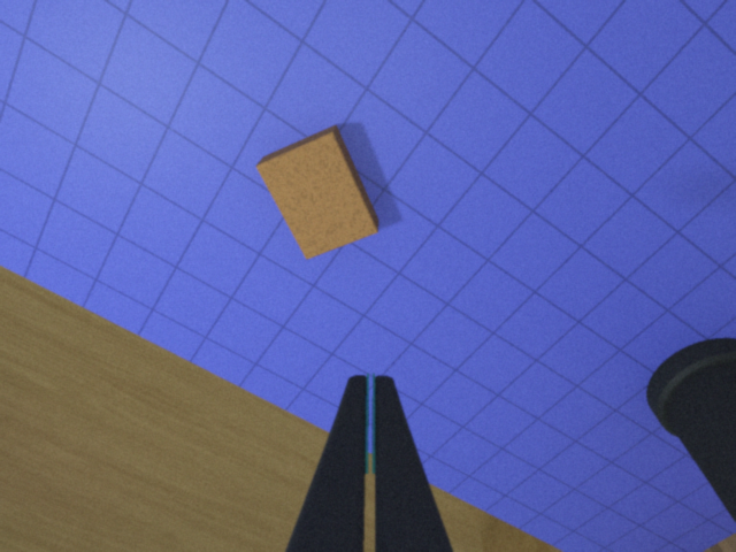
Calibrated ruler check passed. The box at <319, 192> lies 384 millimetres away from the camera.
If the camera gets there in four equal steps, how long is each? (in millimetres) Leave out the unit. 96
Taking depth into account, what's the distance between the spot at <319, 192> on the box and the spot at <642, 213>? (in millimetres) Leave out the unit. 277
